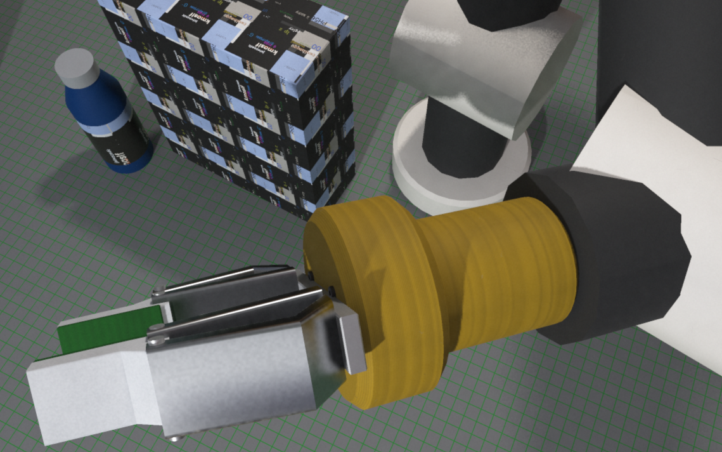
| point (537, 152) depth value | 23.9 in. |
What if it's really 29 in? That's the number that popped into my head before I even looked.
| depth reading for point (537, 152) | 23.9 in. |
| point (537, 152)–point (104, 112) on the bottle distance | 15.3 in. |
